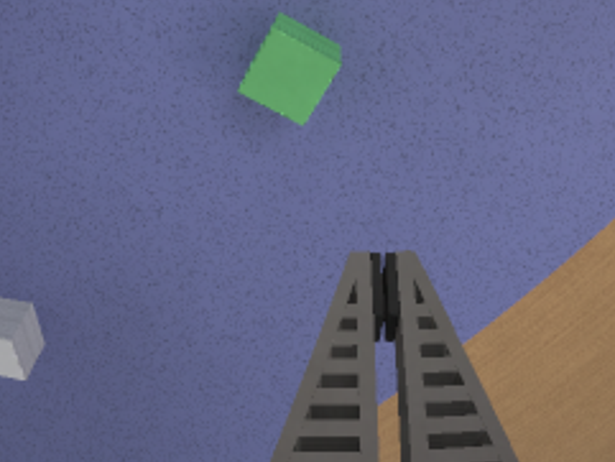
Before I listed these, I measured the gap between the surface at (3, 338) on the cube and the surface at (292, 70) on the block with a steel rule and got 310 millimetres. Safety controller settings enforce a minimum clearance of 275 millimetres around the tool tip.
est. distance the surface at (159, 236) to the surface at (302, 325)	129 millimetres
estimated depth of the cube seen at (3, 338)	401 millimetres
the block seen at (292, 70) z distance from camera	283 millimetres
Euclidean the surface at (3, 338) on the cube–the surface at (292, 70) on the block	310 millimetres
